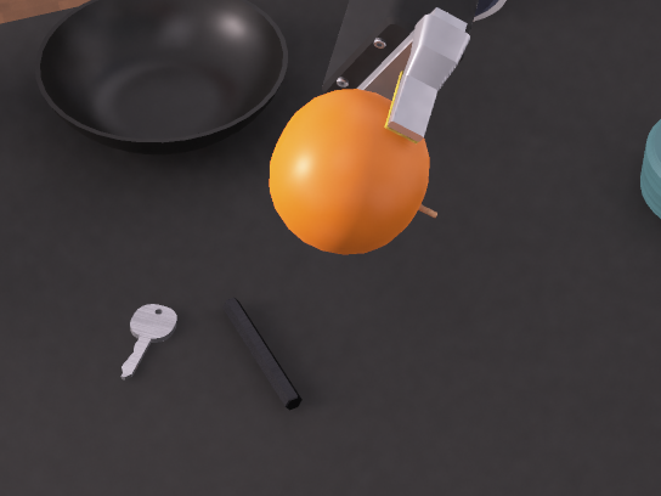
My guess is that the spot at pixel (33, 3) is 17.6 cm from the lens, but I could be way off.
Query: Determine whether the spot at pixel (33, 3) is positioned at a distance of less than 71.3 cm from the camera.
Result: no
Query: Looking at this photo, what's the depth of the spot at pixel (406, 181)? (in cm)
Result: 65.2 cm
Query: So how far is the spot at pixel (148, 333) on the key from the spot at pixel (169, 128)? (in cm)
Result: 16.5 cm
